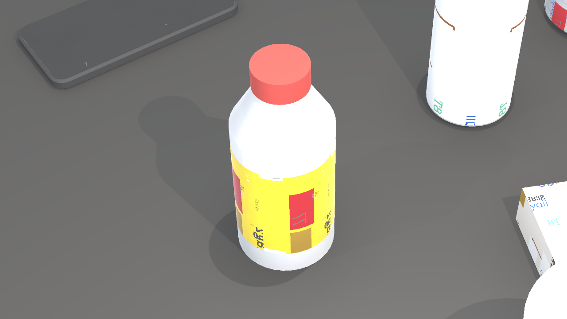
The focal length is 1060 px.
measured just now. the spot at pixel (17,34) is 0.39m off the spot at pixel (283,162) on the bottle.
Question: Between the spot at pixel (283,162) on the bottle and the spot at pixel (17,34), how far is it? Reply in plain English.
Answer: The distance from the spot at pixel (283,162) on the bottle to the spot at pixel (17,34) is 0.39m.

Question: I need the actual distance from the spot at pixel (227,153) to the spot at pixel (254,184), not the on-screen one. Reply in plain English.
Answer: As the crow flies, the spot at pixel (227,153) to the spot at pixel (254,184) is 0.153m.

